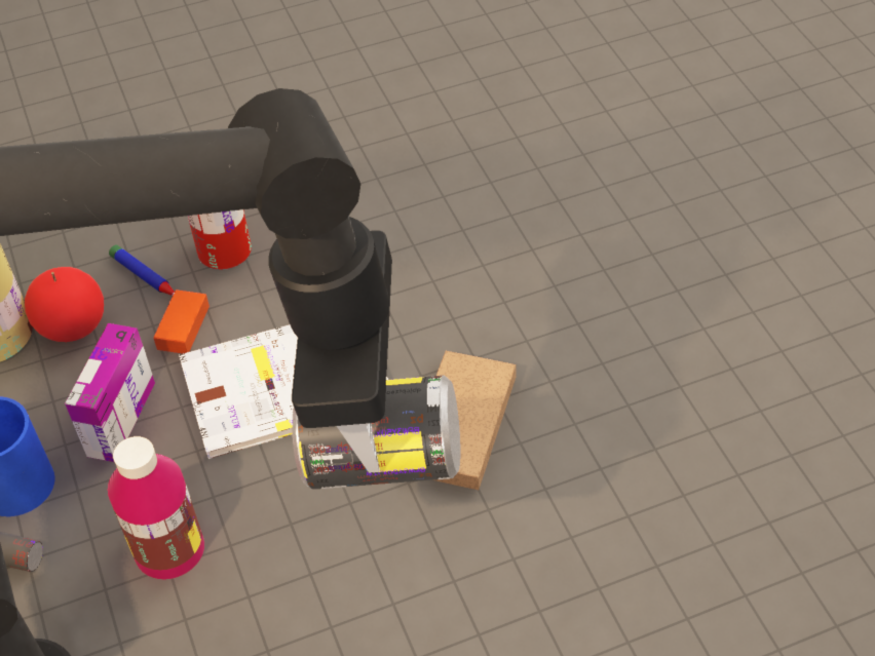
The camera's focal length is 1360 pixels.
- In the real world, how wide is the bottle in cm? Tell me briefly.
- The true width of the bottle is 5.6 centimeters.
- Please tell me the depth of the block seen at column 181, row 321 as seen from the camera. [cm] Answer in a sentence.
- Measured from the camera, the block seen at column 181, row 321 is 126.8 centimeters away.
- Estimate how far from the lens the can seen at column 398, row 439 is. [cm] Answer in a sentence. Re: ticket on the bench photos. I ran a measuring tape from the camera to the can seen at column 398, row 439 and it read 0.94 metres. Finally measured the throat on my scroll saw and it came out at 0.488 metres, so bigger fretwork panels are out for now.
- The can seen at column 398, row 439 is at a depth of 94 centimeters.
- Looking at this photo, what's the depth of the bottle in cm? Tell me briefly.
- Measured from the camera, the bottle is 104.3 centimeters away.
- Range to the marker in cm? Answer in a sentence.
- The range from the camera to the marker is 131.9 centimeters.
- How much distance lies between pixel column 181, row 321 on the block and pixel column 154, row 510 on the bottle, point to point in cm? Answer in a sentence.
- A straight line from pixel column 181, row 321 on the block to pixel column 154, row 510 on the bottle would be 27.4 centimeters long.
